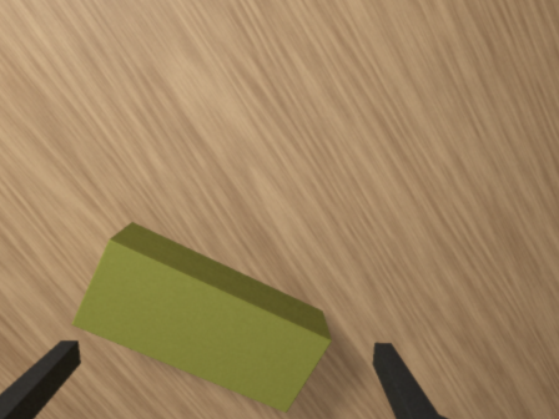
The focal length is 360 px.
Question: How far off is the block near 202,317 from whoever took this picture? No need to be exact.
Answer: 0.19 metres

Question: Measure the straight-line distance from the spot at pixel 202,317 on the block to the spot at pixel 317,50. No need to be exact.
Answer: 0.15 metres

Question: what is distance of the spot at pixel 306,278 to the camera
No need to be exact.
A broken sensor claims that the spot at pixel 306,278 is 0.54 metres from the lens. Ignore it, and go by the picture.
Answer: 0.22 metres

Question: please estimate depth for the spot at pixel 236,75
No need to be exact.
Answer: 0.19 metres

